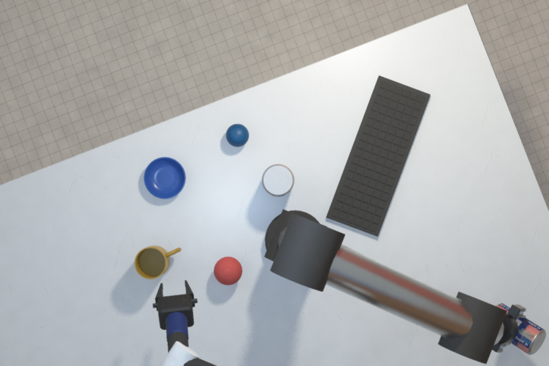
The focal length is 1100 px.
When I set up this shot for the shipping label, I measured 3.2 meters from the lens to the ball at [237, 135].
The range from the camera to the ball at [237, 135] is 3.2 meters.
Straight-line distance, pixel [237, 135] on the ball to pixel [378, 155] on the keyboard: 0.4 meters.
